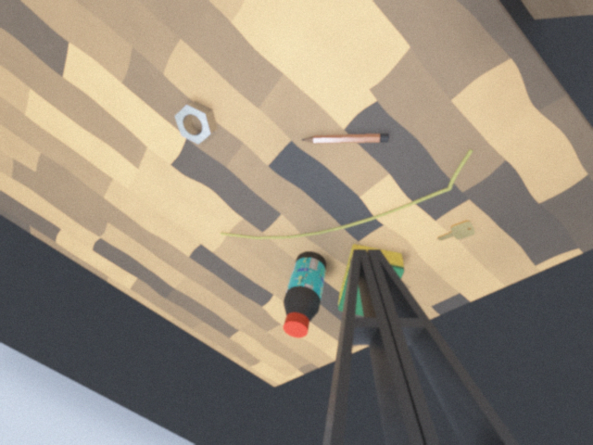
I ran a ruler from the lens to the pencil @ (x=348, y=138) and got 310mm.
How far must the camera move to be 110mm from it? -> 200mm
